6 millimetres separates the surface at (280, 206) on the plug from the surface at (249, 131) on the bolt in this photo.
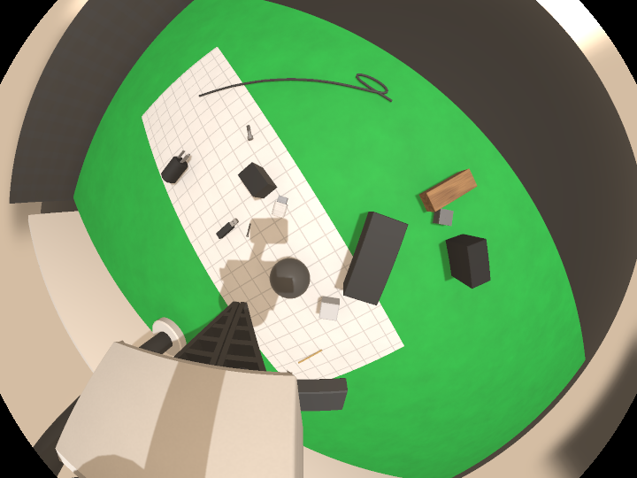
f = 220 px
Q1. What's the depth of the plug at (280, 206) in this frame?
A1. 308 millimetres

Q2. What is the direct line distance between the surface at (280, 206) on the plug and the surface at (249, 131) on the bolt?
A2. That 6 millimetres doesn't fit this picture. I'd estimate 132 millimetres.

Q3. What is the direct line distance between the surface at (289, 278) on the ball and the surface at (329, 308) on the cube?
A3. 77 millimetres

